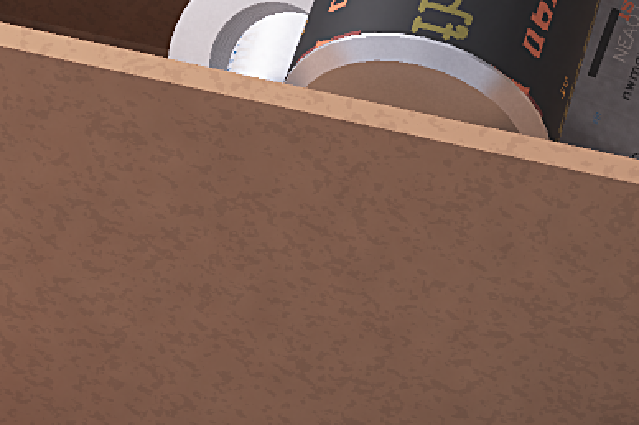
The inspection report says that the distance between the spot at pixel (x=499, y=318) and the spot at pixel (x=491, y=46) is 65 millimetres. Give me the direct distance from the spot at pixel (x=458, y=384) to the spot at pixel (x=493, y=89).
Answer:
~81 millimetres
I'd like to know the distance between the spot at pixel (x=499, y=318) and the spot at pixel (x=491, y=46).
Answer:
65 millimetres
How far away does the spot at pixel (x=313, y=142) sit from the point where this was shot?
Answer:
~887 millimetres
